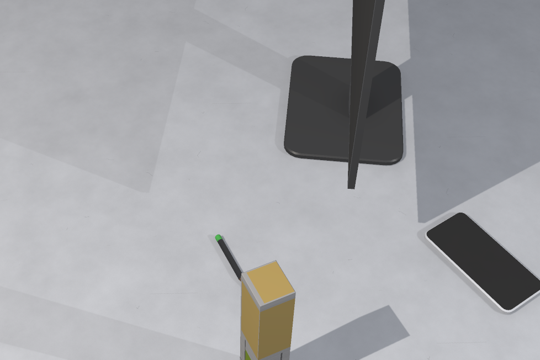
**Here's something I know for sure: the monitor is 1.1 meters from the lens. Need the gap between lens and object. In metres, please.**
1.1 meters

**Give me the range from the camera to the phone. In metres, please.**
approx. 0.911 meters

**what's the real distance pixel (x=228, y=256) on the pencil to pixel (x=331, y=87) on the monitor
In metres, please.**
approx. 0.303 meters

